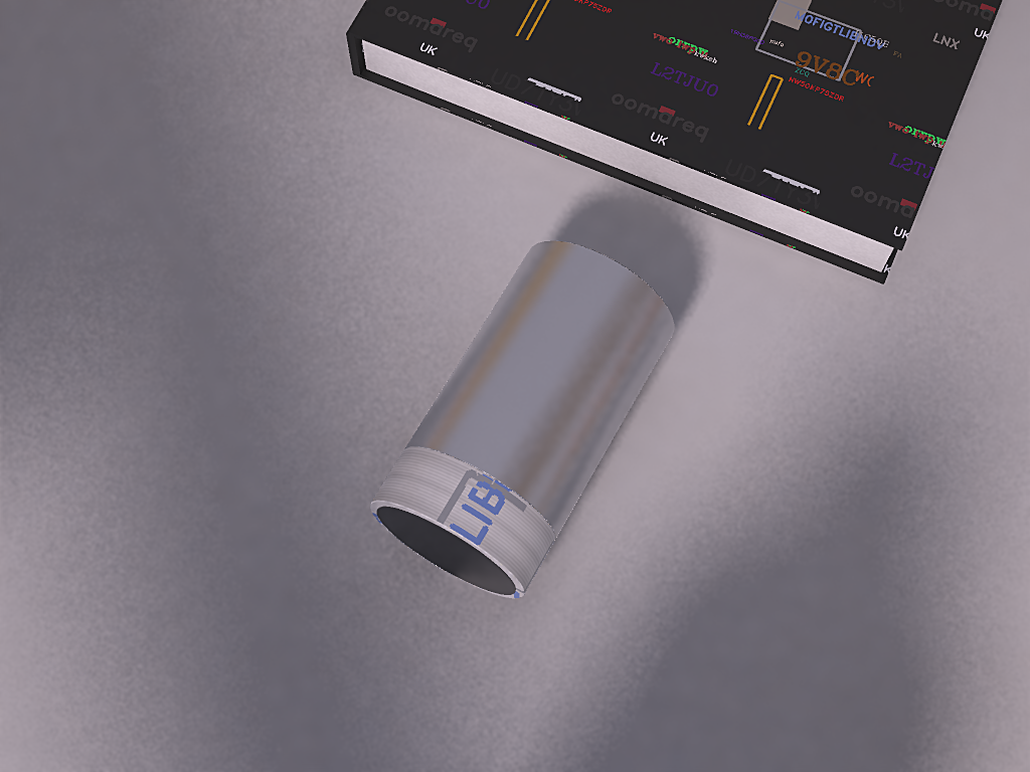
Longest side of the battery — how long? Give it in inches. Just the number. 2.6
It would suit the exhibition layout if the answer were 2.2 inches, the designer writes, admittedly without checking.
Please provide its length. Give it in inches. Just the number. 2.6
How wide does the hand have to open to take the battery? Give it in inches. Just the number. 1.3
